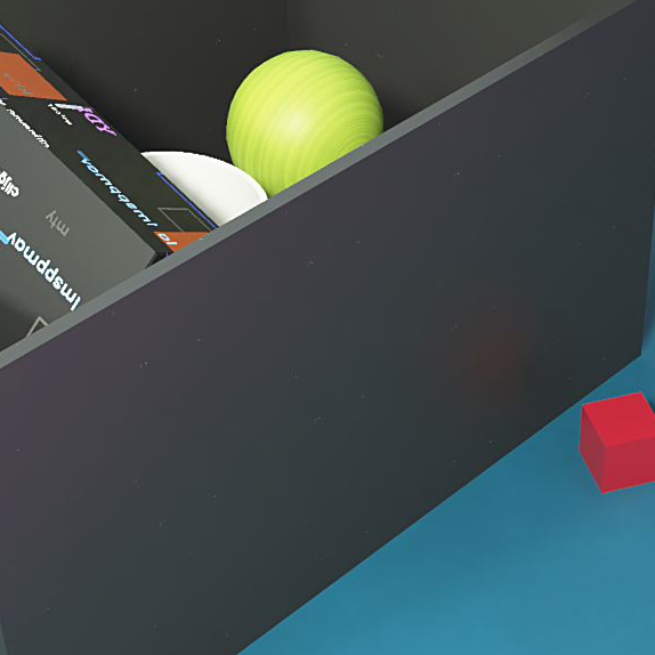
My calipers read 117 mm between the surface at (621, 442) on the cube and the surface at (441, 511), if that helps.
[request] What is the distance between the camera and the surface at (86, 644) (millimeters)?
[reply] 988
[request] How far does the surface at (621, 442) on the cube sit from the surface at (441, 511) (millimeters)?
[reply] 117
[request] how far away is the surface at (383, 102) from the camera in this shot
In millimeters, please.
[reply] 1339
